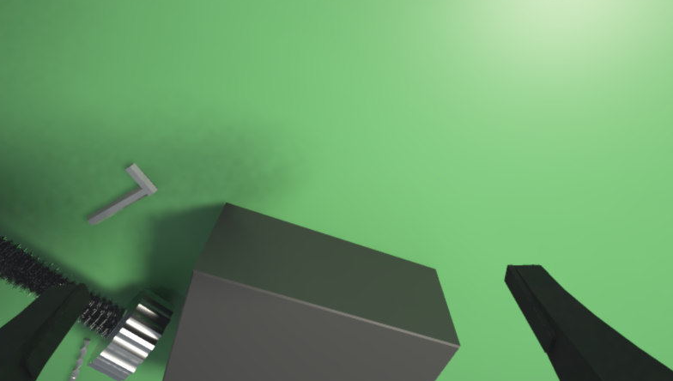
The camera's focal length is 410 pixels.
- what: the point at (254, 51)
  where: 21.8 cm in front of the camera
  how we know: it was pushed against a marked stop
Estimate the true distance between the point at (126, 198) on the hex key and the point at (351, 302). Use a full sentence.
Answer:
As the crow flies, the point at (126, 198) on the hex key to the point at (351, 302) is 14.8 cm.
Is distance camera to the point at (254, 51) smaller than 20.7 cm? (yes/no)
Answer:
No.
